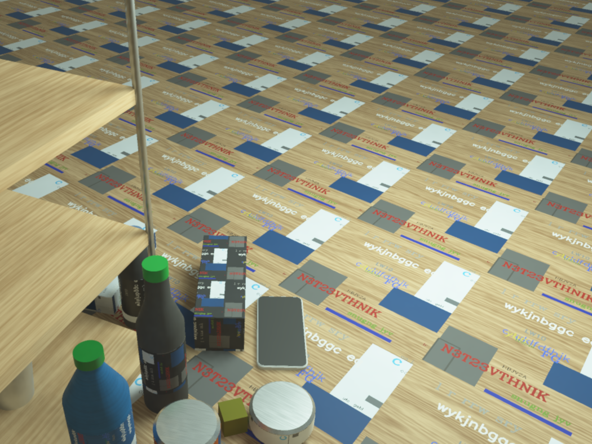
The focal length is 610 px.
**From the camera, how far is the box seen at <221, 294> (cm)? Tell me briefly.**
Estimated at 91 cm.

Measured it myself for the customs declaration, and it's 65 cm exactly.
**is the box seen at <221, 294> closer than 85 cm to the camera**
Yes.

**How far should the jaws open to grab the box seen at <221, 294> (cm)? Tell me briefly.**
5 cm wide.

